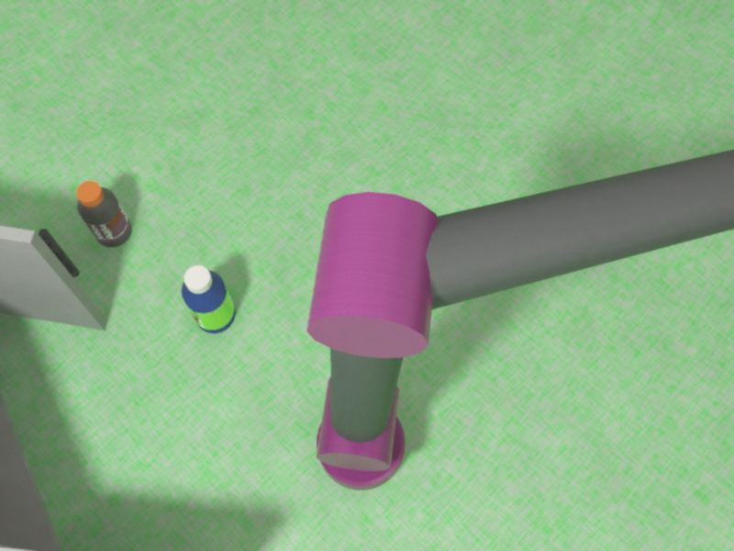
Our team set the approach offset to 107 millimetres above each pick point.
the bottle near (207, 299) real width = 51 millimetres
